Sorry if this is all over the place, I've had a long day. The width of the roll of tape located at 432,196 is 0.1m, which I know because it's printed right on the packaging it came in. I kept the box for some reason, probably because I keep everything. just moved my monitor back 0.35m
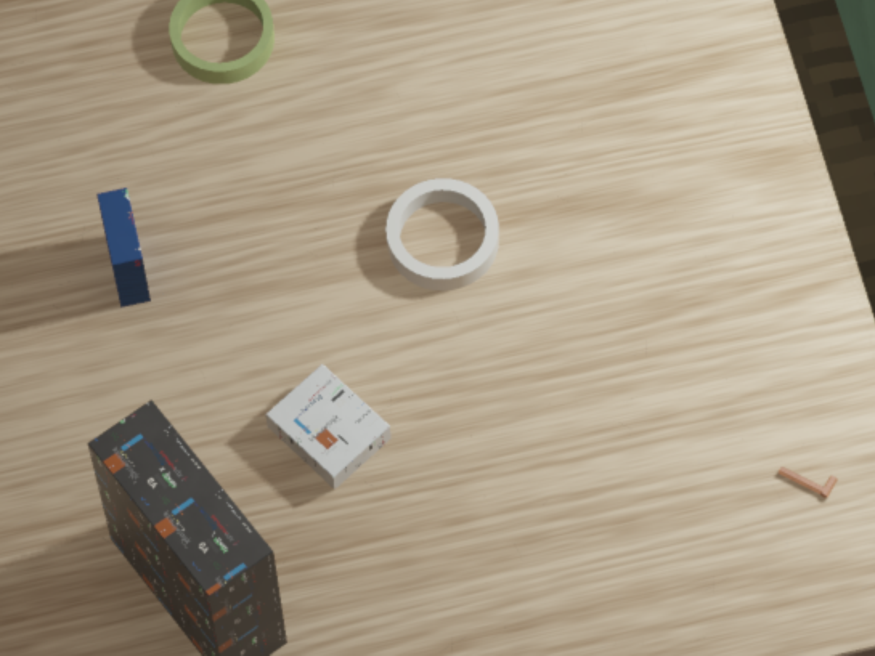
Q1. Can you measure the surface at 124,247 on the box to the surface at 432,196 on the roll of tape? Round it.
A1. Around 0.3m.

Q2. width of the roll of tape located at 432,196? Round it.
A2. 0.1m.

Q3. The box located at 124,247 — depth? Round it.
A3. Around 3.5m.

